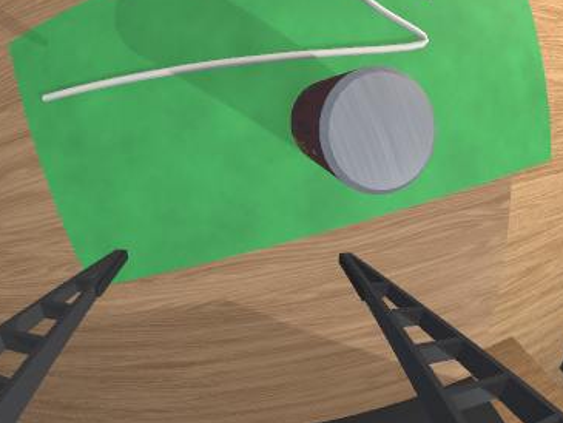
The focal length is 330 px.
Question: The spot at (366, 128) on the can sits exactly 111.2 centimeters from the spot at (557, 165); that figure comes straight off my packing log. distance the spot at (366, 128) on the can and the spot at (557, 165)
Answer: The straight-line distance between the spot at (366, 128) on the can and the spot at (557, 165) is 111.2 centimeters.

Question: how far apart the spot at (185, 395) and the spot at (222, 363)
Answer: The distance from the spot at (185, 395) to the spot at (222, 363) is 5.8 centimeters.

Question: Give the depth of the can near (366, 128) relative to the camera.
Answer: The can near (366, 128) has a depth from the camera of 12.5 centimeters.

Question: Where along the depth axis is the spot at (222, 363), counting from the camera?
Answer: In camera coordinates, the spot at (222, 363) has a depth of 25.2 centimeters.

